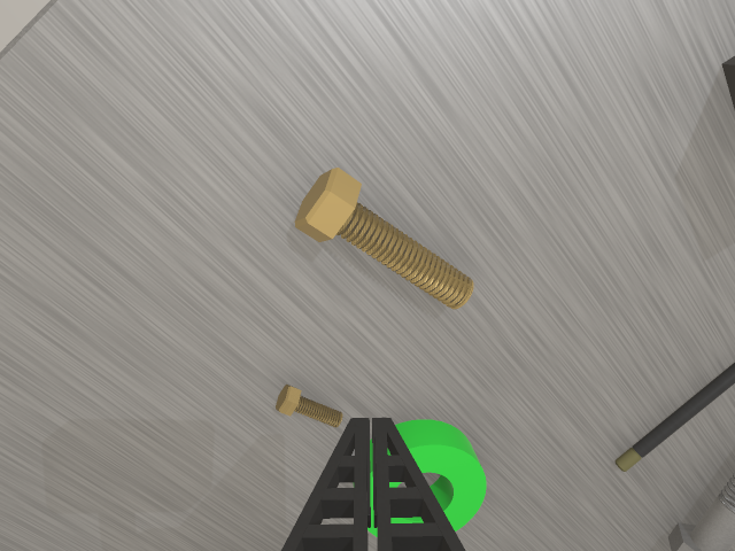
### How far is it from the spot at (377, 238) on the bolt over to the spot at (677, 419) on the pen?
8 inches

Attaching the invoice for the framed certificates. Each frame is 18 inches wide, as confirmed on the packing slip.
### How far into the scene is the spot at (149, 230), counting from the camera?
9 inches

